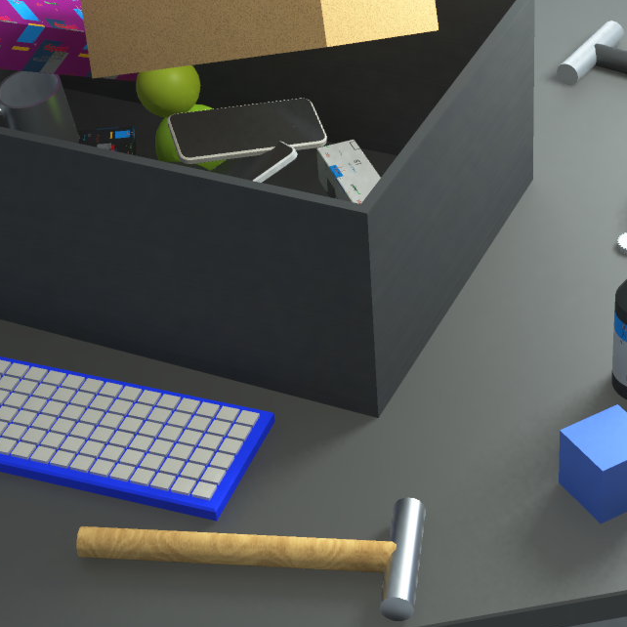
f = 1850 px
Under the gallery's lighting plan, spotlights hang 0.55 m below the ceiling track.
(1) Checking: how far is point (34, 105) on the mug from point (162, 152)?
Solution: 0.14 m
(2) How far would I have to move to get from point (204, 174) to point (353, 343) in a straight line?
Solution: 0.19 m
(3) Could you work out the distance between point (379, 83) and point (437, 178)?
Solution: 0.3 m
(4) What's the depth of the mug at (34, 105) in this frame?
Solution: 1.89 m
